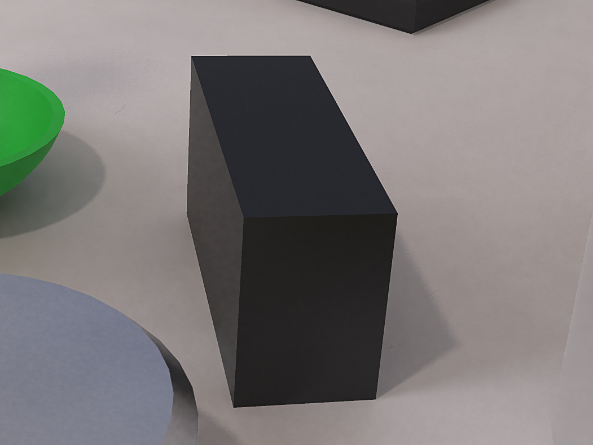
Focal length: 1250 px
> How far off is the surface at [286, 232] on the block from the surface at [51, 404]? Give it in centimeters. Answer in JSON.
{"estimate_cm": 6.2}
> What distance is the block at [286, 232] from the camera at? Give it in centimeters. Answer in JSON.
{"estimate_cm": 23.7}
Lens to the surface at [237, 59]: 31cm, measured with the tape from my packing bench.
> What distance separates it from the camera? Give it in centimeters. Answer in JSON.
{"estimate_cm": 31}
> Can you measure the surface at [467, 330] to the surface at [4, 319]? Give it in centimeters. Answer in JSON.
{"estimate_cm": 11.6}
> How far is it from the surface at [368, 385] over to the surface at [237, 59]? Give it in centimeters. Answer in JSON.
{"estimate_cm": 9.4}
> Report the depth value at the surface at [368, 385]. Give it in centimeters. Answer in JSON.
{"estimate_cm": 26}
